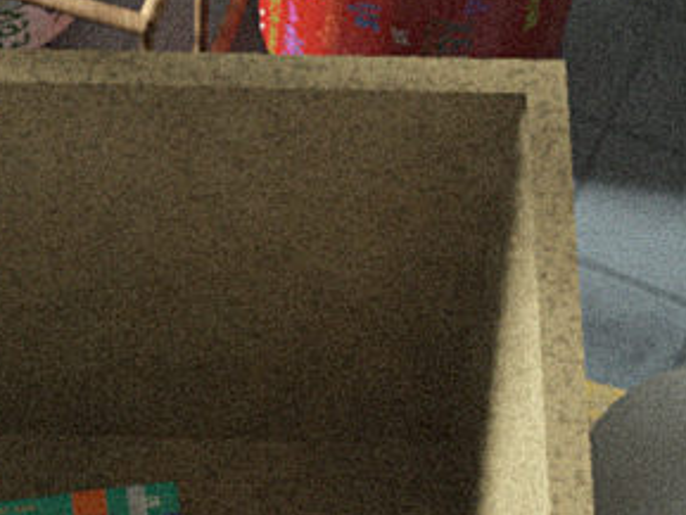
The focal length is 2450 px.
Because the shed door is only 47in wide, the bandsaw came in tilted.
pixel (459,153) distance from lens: 21.1in
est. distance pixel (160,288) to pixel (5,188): 2.2in
